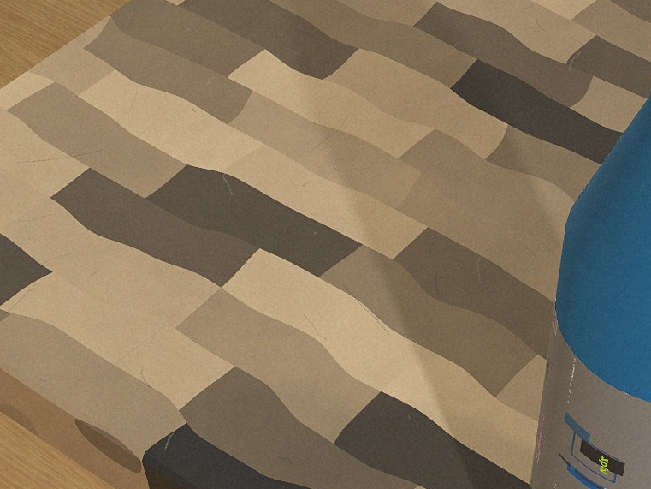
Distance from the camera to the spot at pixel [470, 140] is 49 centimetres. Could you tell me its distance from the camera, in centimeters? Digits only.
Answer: 49
